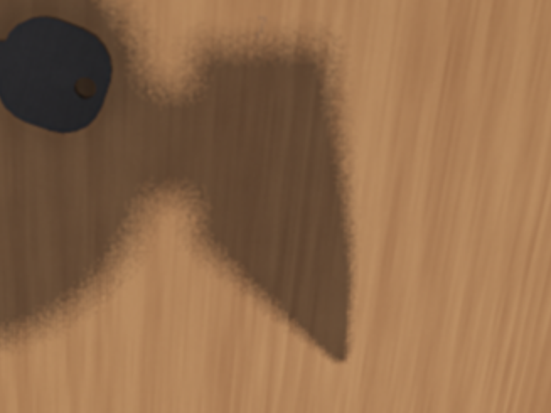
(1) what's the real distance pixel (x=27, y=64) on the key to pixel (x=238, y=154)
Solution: Roughly 4.2 cm.
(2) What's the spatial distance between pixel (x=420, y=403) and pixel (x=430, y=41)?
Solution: Around 8 cm.
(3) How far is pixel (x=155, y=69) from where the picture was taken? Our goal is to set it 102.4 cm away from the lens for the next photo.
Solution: About 13.8 cm.
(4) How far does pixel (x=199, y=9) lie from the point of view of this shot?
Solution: 13.6 cm, roughly.
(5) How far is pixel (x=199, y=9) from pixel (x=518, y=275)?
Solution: approx 8.7 cm
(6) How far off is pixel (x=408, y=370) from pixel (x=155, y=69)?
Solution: Close to 8.5 cm.
